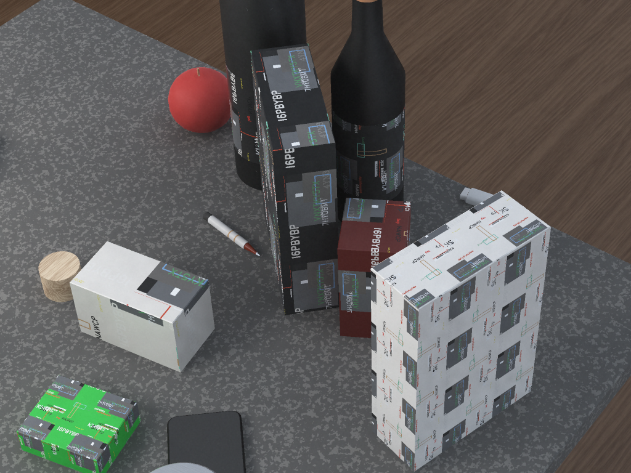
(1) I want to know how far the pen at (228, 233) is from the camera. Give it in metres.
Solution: The pen at (228, 233) sits about 1.47 m away.
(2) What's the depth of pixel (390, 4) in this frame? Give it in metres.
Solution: The depth is 3.09 m.
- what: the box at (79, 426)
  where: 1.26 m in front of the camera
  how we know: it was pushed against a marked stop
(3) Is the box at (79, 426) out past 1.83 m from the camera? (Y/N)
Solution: N
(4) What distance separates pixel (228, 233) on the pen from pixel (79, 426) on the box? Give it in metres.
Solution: Straight line: 0.3 m.
